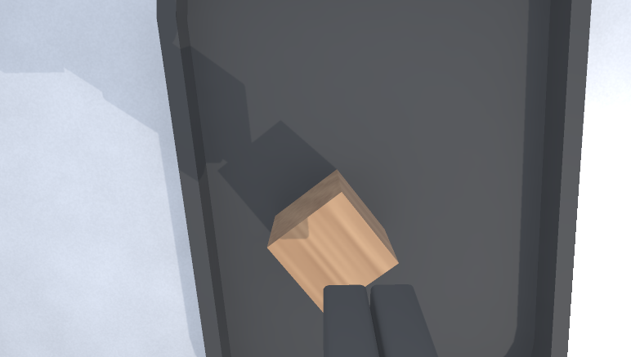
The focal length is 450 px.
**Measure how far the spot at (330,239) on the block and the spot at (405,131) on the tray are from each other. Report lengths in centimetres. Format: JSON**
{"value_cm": 4.3}

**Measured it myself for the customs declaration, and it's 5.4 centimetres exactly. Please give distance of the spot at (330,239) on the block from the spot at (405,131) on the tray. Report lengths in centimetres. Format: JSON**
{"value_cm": 5.4}

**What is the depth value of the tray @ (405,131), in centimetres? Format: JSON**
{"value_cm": 17.5}

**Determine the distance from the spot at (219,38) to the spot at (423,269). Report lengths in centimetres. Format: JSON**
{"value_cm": 12.2}

